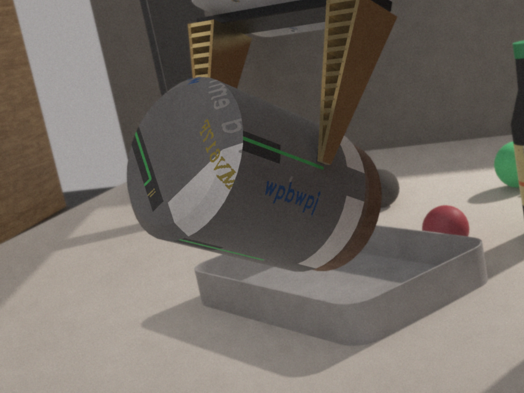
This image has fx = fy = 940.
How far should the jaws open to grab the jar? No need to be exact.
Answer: approx. 8 cm
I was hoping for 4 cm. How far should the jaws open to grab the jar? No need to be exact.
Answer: approx. 8 cm
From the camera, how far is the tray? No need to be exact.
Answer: approx. 107 cm
